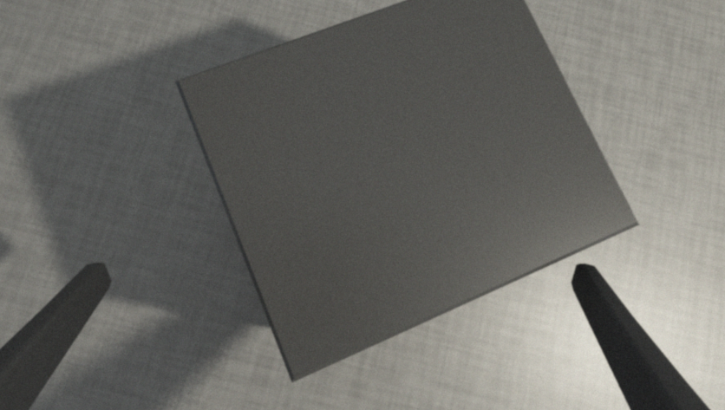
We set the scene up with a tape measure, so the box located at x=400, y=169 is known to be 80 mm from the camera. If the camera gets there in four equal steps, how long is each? 20 mm
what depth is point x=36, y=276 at 139 mm
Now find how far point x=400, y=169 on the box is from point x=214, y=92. 35 mm
